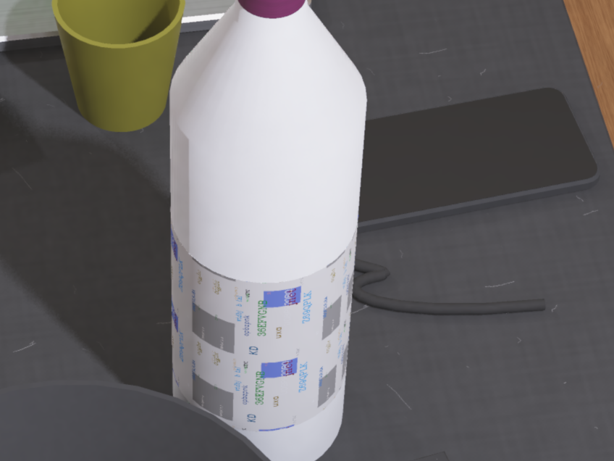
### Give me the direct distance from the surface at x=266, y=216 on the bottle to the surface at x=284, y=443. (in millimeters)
175

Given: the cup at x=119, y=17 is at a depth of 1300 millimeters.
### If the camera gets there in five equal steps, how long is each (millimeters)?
260

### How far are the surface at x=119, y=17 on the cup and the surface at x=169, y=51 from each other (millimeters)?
54

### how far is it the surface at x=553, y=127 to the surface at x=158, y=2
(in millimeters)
217

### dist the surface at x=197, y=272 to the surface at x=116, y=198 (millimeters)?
215

